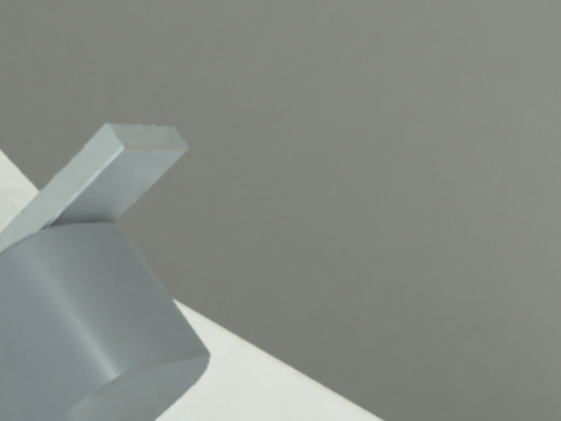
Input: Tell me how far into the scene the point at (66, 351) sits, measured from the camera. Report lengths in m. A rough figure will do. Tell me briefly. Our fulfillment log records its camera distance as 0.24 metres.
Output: The point at (66, 351) has a depth from the camera of 0.24 metres.
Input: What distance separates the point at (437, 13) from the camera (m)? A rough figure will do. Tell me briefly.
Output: The point at (437, 13) sits 1.27 metres from the camera.
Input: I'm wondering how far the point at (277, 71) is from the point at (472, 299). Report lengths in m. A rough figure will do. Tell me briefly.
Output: The 3D distance between the point at (472, 299) and the point at (277, 71) comes to 0.25 metres.
